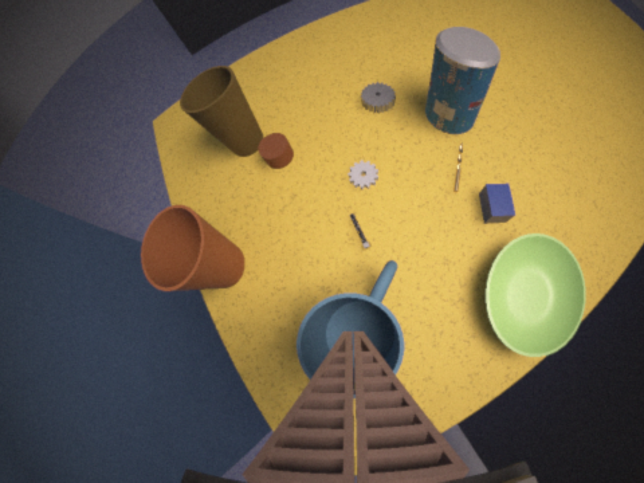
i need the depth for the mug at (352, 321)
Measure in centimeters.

28

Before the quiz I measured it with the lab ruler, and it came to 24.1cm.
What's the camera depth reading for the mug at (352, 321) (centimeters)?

24.1

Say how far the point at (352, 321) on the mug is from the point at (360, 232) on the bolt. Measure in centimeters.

7.9

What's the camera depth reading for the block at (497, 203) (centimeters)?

21.8

